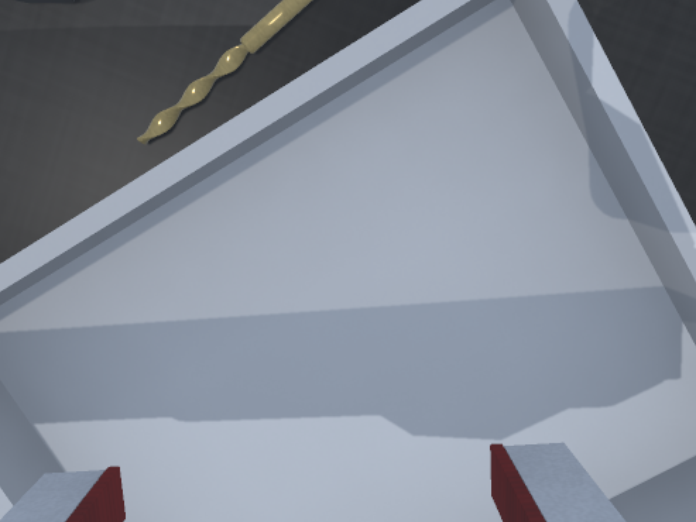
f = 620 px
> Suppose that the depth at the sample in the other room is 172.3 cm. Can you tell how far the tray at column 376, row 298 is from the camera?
14.9 cm
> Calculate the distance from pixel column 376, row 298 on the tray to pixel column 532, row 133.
5.2 cm
